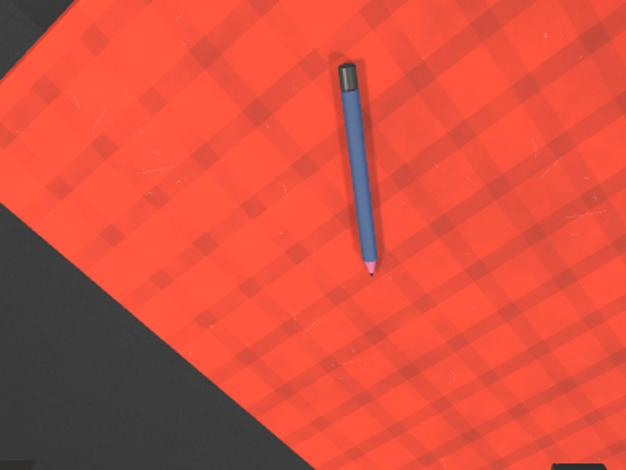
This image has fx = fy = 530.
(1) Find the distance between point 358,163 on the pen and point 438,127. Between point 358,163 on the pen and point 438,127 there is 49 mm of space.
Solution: 49 mm
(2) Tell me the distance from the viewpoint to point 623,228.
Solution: About 320 mm
